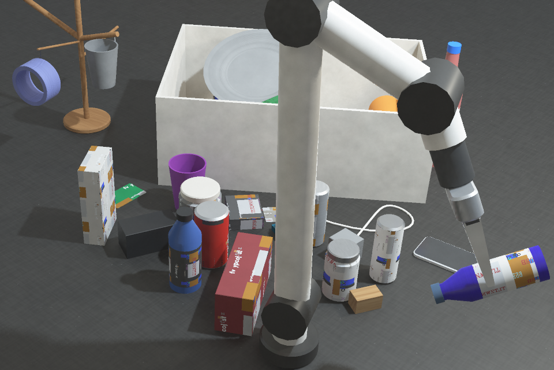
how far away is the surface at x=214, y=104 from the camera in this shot approx. 1.75 m
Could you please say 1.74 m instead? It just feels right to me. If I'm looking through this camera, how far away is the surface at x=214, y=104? approx. 1.75 m
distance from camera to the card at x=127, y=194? approx. 1.82 m
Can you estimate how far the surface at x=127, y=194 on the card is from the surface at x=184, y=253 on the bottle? approx. 0.37 m
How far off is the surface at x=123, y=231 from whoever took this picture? approx. 1.62 m
